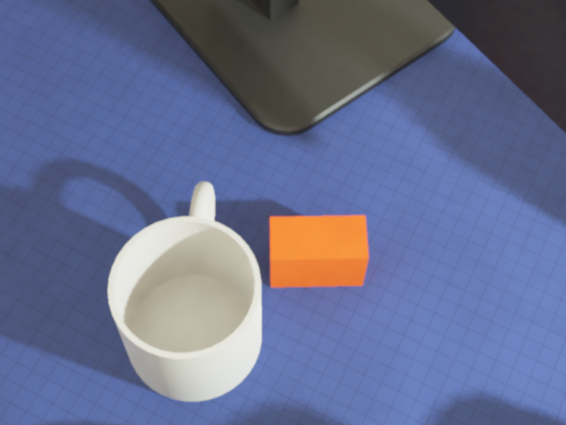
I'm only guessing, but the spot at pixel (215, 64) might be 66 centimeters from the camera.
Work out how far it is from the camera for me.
65.2 centimeters
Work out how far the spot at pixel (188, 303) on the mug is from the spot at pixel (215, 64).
17 centimeters
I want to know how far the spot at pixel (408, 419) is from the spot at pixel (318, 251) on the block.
10.8 centimeters
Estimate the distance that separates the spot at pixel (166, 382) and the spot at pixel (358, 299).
12.8 centimeters
